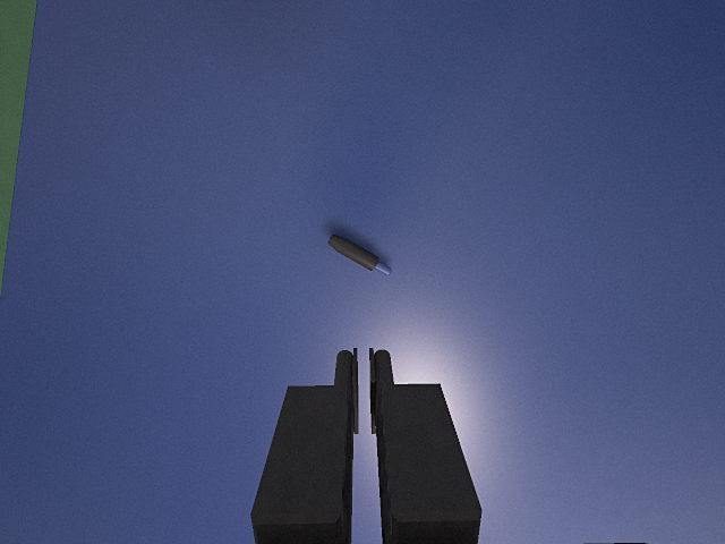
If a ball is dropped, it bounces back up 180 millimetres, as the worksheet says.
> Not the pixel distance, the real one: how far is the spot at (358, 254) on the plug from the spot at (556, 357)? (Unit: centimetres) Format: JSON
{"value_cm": 15.8}
